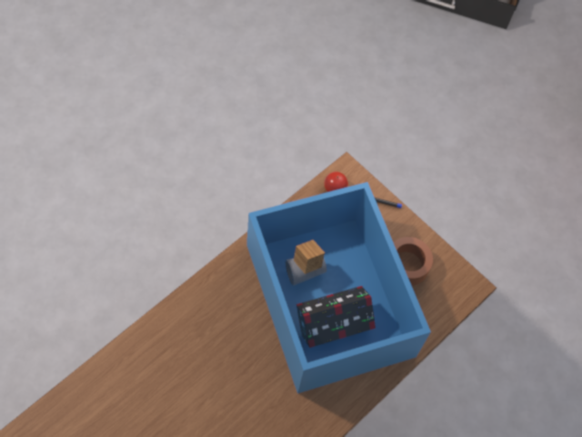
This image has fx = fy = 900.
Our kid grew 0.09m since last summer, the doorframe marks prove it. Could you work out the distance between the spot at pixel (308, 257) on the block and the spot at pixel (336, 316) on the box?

0.15m

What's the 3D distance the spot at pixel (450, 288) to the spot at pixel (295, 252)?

0.41m

